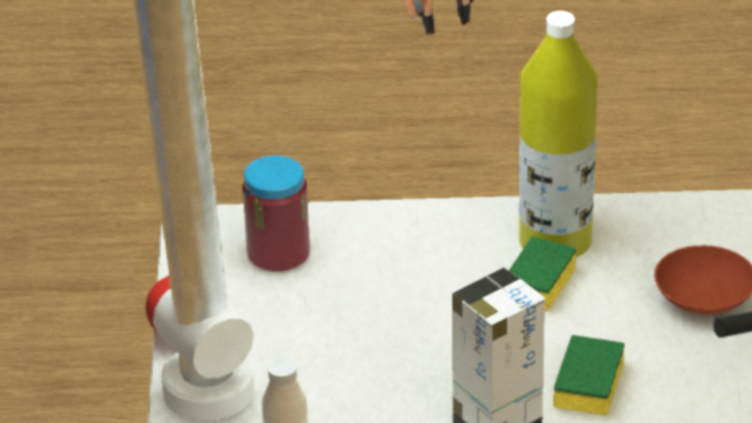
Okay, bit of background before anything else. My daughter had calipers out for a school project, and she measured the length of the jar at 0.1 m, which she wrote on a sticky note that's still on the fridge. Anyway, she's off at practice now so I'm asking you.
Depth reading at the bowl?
Around 2.29 m
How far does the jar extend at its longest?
0.1 m
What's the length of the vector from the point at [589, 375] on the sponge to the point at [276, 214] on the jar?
Around 0.31 m
